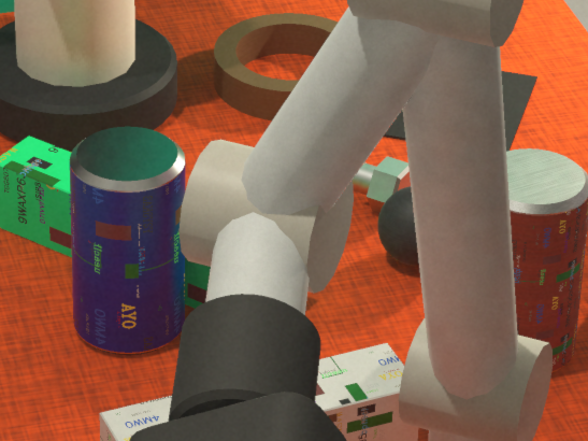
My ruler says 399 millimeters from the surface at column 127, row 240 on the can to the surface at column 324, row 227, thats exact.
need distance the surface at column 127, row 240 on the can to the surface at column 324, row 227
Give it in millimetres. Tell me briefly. Straight line: 399 millimeters.
